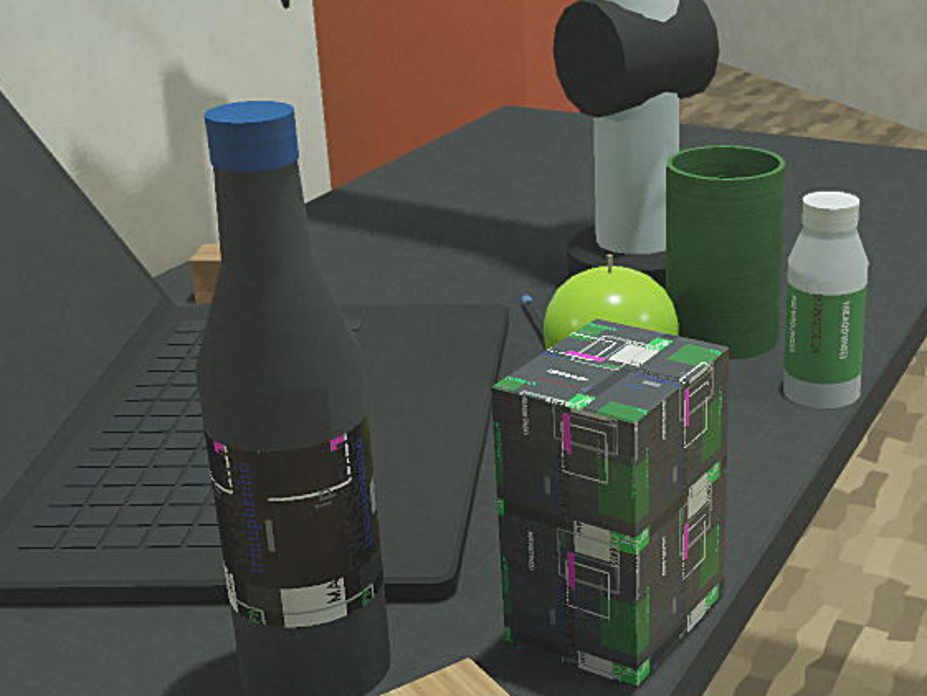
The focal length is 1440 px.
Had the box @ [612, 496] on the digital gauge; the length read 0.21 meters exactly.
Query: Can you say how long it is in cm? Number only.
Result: 21
